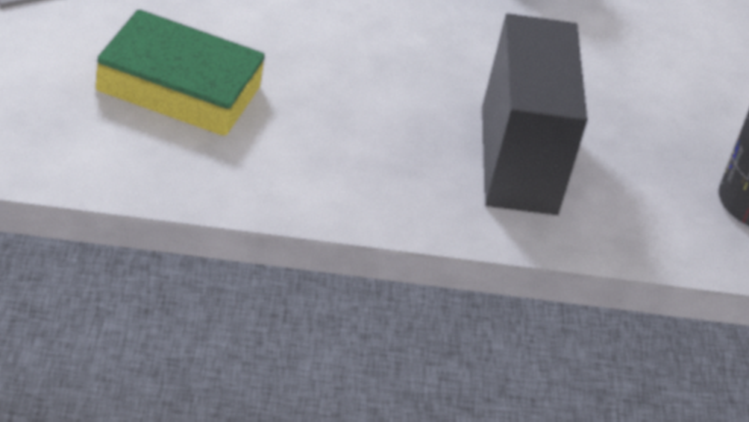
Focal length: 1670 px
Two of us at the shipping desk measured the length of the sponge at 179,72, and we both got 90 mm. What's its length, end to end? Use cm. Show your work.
Real size = 9.0 cm (from the question)
No estimate is needed, so the answer is 9.0 cm.
